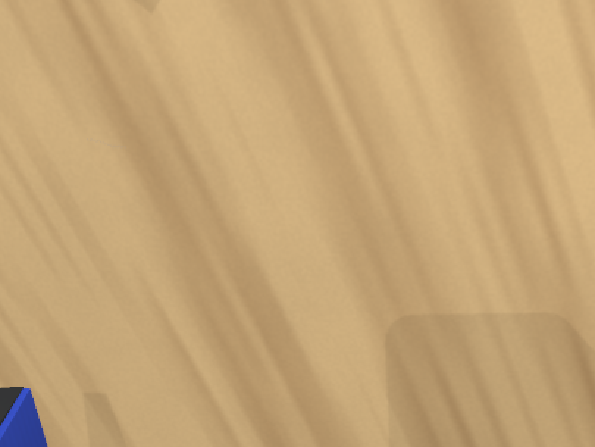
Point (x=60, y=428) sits 11.9 centimetres from the camera.
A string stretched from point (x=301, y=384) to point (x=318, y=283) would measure 2.1 centimetres.
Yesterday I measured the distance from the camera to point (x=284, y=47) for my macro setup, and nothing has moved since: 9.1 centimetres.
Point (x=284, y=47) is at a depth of 9.1 centimetres.
